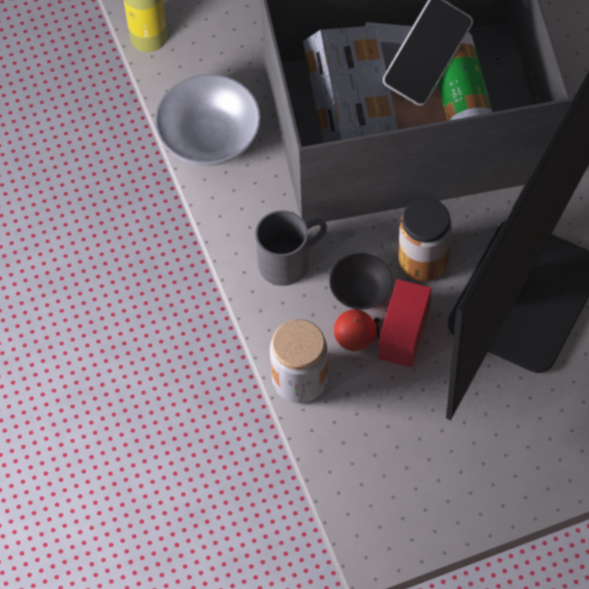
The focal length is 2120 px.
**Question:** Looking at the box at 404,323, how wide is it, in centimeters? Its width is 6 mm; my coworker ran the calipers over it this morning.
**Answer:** It looks closer to 6cm, so I'd double-check that 6 mm.

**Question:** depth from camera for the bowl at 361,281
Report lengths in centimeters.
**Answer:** 316cm

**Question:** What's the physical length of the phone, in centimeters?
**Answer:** 15cm

